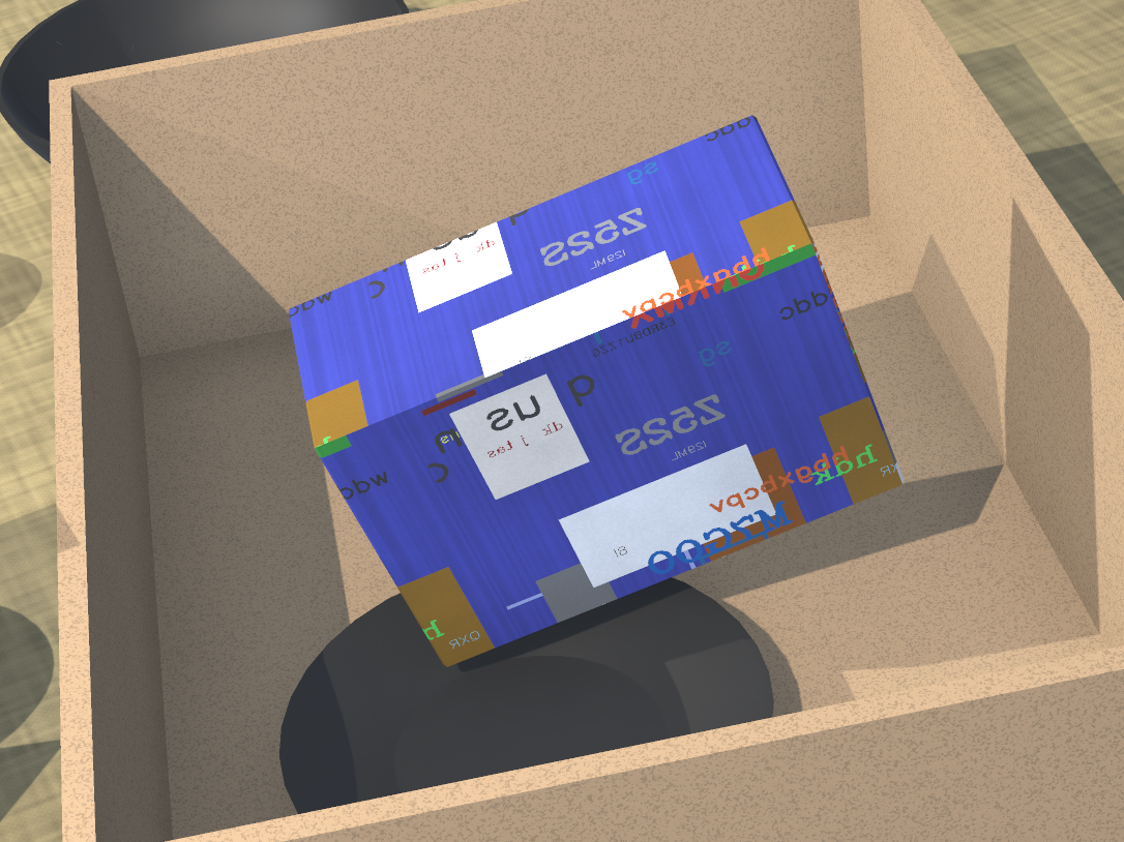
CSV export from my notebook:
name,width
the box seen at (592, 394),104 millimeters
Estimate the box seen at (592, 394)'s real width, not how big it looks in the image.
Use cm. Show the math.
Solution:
True span ≈ 10.4 cm (from the question)
No estimate is needed, so the answer is 10.4 cm.
